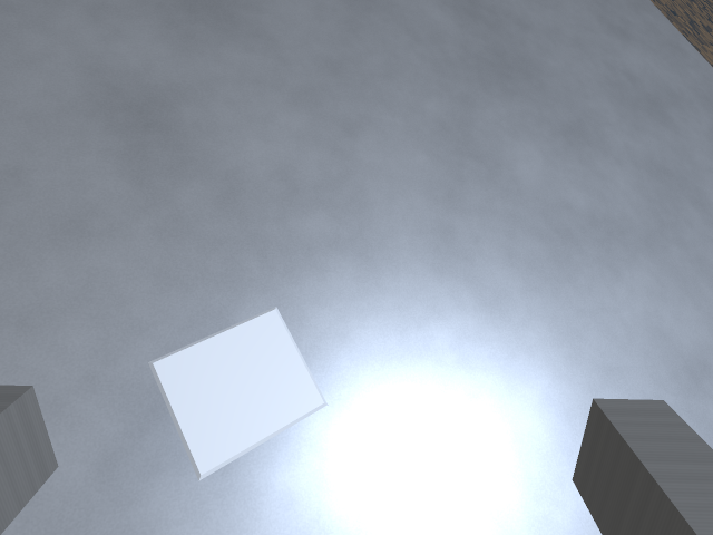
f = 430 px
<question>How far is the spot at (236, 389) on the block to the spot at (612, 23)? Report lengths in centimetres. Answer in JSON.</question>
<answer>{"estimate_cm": 45.8}</answer>
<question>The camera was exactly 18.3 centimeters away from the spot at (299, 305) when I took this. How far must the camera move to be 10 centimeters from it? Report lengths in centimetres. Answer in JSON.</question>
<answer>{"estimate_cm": 8.3}</answer>
